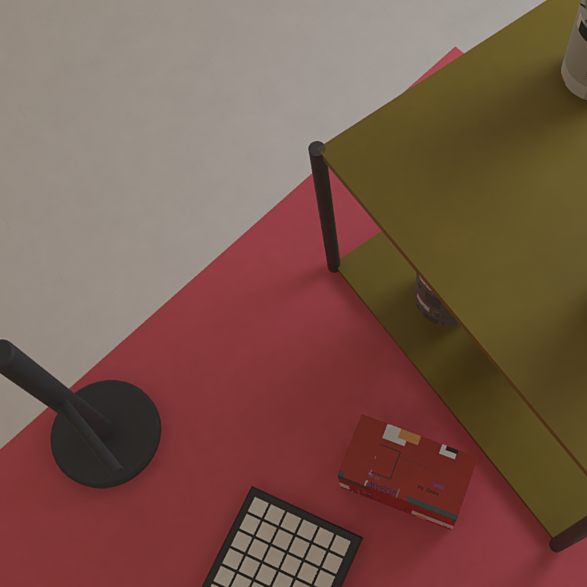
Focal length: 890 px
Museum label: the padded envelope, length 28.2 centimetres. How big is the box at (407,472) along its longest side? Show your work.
Distance from the camera ≈ 89.2 cm
Endpoints: (348, 449), (465, 494)
Size in the image = √((465 - 348)² + (494 - 449)²) = 125 px
Actual size = distance from the camera · size in the image / focal length = 89.2 · 125 / 890 = 12.5 cm
